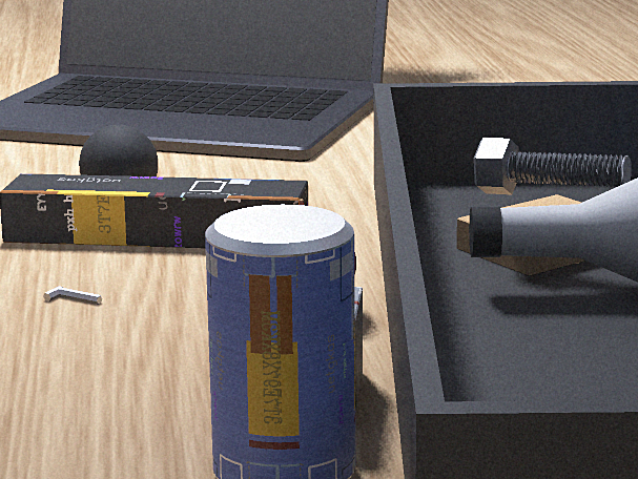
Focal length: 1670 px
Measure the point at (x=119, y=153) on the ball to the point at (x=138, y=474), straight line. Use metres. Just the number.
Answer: 0.43
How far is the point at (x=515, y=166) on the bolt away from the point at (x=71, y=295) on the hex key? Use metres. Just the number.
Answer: 0.281
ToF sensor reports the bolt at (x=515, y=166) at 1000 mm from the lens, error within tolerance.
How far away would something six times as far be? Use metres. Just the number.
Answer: 6
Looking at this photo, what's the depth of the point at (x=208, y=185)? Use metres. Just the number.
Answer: 1.088
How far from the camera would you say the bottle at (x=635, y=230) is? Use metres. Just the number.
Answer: 0.939
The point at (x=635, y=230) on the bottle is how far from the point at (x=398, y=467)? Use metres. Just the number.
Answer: 0.252
